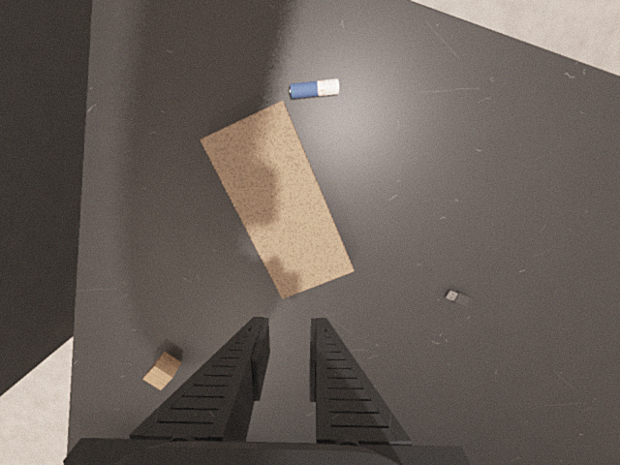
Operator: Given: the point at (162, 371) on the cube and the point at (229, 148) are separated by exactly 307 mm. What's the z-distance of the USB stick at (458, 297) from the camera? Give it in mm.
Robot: The camera is 378 mm from the USB stick at (458, 297).
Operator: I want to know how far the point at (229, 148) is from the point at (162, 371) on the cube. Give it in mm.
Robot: It's 307 mm.
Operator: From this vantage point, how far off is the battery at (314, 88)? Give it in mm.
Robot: The depth is 299 mm.
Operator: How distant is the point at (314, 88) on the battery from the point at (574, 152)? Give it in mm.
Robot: Straight line: 306 mm.
